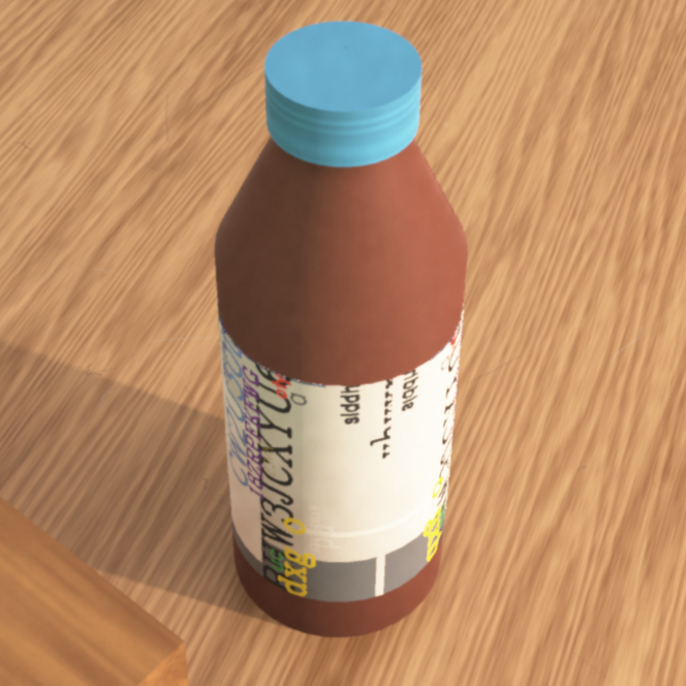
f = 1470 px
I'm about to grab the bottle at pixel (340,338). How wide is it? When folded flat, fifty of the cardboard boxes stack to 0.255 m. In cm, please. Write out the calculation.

Depth ≈ 30.9 cm
Edge pixels: (220, 335), (461, 322)
Span in pixels = √((461 - 220)² + (335 - 322)²) = 241 px
True span = depth × span in pixels / focal length = 30.9 × 241 / 1470 = 5.1 cm
